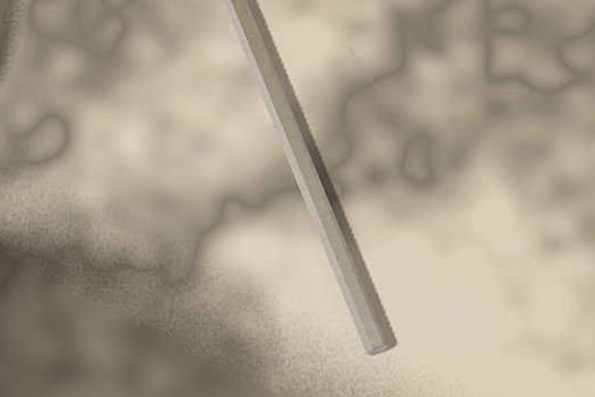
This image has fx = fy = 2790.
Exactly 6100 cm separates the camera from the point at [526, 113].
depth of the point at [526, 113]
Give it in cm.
About 44.4 cm, going by the photo. Is 6100 cm a typo?
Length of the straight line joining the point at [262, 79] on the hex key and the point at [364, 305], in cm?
4.1 cm
